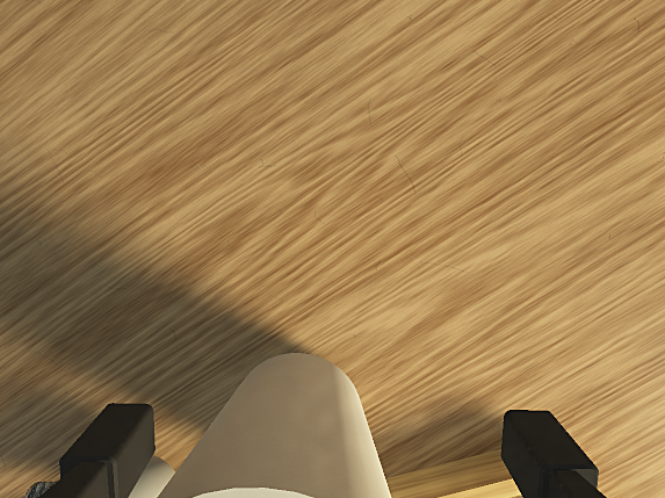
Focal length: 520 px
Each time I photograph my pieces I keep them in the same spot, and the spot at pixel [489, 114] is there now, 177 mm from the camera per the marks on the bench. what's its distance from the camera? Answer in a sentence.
No need to estimate: it's 177 mm.
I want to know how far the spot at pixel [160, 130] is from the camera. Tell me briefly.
Depth: 180 mm.
